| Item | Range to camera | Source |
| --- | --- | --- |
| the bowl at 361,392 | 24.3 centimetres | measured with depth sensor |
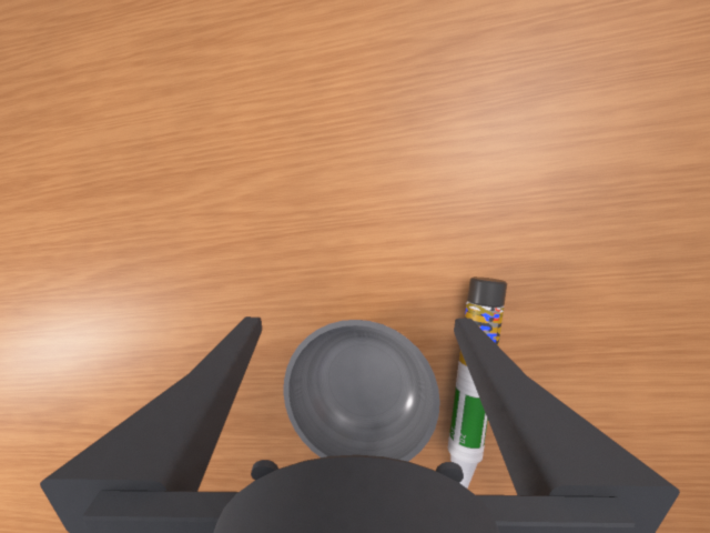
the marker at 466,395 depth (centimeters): 21.3
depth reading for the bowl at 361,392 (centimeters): 24.3
